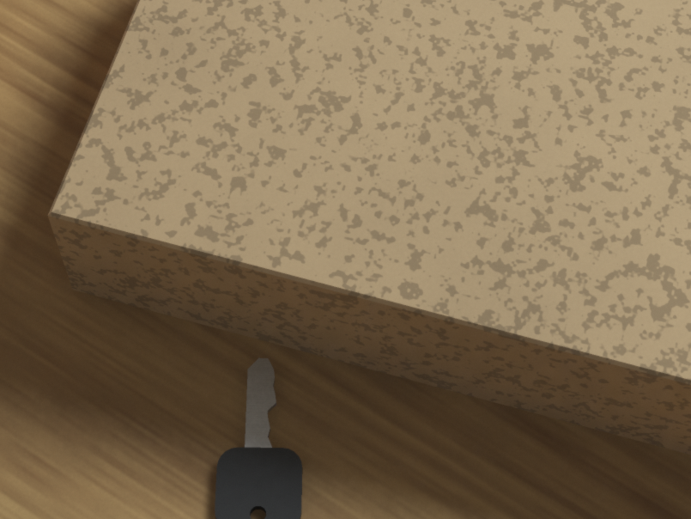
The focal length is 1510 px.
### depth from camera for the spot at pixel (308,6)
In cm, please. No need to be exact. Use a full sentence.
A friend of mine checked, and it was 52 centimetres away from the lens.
The camera is separated from the spot at pixel (308,6) by 52 centimetres.

